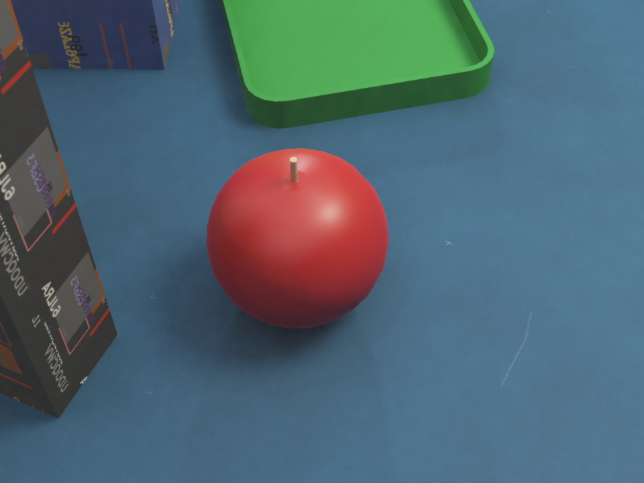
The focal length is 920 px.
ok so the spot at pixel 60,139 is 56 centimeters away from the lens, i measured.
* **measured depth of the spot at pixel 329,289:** 42.1 centimeters
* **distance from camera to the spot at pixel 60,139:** 56 centimeters
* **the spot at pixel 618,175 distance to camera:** 53.6 centimeters
